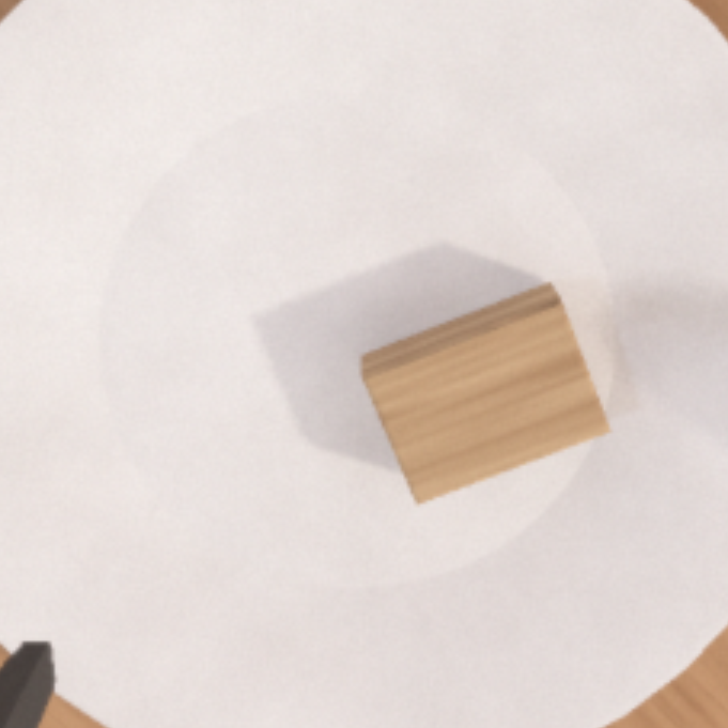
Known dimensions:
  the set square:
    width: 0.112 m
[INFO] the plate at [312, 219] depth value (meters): 0.301
